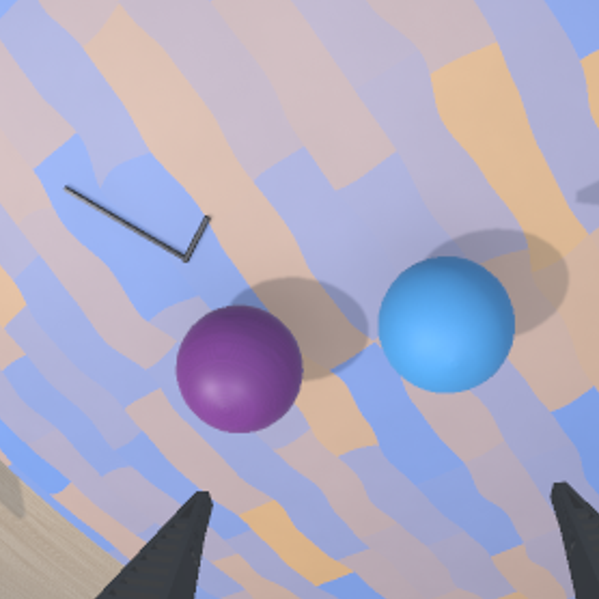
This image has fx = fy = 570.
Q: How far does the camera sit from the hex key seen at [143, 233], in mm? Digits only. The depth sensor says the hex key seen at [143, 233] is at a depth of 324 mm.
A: 324
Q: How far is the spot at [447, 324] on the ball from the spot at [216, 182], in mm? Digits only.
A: 146
